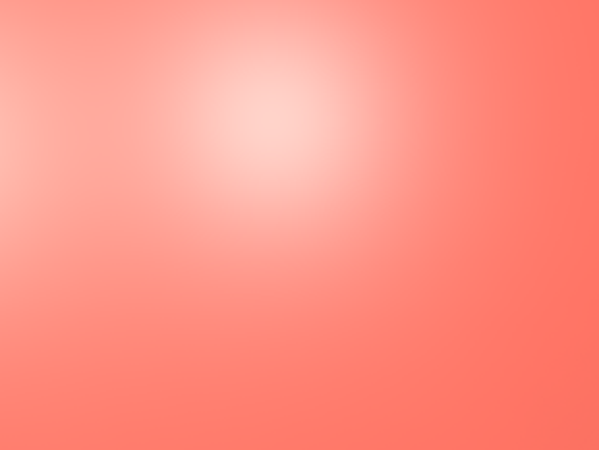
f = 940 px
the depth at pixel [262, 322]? The distance between the lens and pixel [262, 322] is 388 mm.
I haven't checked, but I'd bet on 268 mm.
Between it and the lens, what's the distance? Relative to the camera, pixel [262, 322] sits at a depth of 388 mm.
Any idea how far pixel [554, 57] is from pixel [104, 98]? In the real scene, pixel [554, 57] and pixel [104, 98] are separated by 183 mm, point to point.
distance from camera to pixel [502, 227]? Pixel [502, 227] has a depth from the camera of 380 mm.
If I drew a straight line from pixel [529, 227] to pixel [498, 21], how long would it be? The distance from pixel [529, 227] to pixel [498, 21] is 85 mm.
